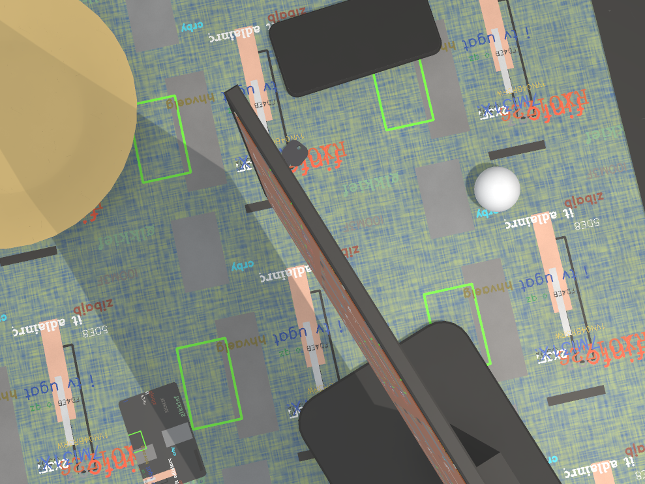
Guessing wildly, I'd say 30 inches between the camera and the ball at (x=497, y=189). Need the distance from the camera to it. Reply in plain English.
The depth is 36 inches.
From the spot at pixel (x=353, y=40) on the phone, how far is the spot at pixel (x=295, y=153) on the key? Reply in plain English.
Estimated: 4.5 inches.
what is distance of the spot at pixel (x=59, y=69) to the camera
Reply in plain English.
I'd say 38 inches.
